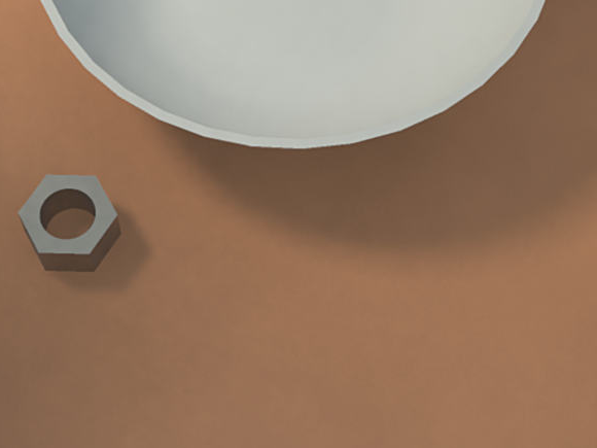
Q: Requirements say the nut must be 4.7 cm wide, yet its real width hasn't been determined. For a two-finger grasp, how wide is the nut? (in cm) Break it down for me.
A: Distance from the camera ~ 37.3 cm
Edge pixels: (31, 243), (110, 203)
Apparent size = sqrt((110 - 31)**2 + (243 - 203)**2) = 89 px
Focal length ~ 1270 px
Actual size = distance from the camera * apparent size / focal length = 37.3 * 89 / 1270 = 2.6 cm
